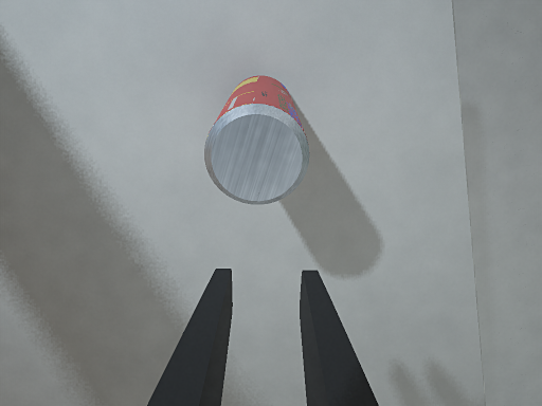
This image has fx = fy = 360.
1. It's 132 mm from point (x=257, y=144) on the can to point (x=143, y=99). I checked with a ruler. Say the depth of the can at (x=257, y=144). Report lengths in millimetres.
about 138 mm
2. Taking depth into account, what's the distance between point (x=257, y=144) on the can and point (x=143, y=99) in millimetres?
132 mm
